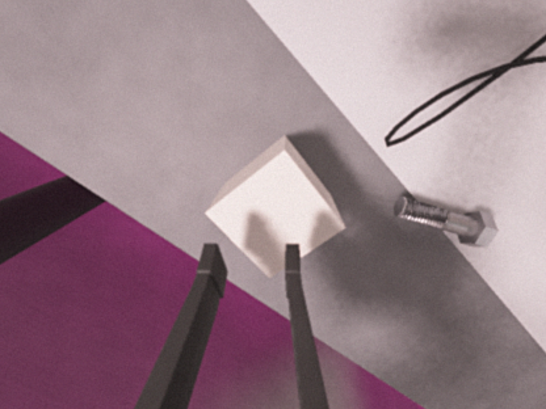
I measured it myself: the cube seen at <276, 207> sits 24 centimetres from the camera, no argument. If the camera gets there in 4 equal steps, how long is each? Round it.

6 centimetres

